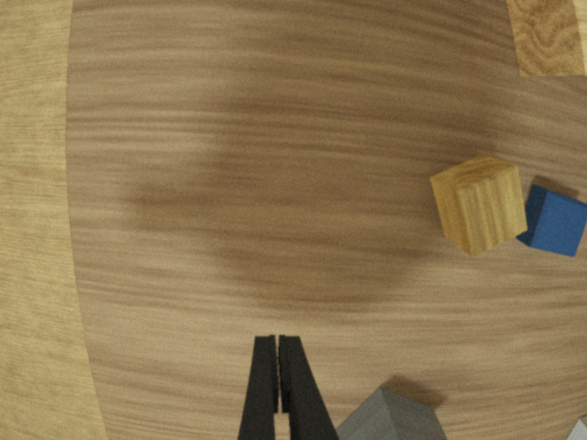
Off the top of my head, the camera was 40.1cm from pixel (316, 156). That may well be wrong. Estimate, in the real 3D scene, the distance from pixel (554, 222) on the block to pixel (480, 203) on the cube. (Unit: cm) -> 4.6cm
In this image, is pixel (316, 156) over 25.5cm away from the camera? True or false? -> false
